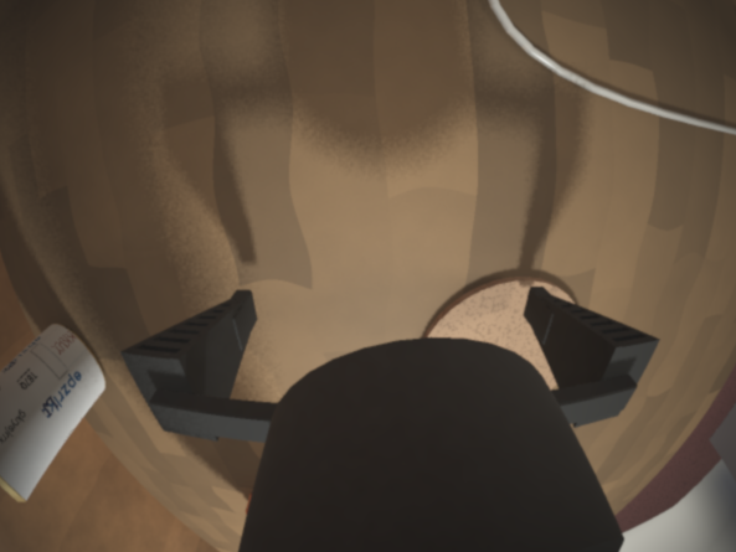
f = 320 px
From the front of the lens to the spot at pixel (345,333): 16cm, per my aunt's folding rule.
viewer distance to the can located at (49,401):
12.6cm
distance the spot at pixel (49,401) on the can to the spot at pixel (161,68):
21.6cm
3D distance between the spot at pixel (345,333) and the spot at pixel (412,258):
5.1cm
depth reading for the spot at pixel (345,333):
16cm
